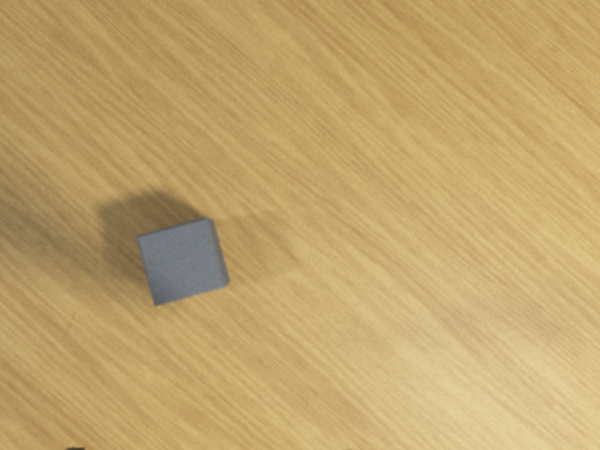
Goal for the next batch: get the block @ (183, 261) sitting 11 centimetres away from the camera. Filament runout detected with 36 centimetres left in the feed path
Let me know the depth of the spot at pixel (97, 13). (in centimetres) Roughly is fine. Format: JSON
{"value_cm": 17}
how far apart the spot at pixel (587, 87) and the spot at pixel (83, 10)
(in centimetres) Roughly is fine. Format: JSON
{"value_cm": 21}
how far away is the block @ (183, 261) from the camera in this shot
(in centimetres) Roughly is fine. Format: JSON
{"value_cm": 14}
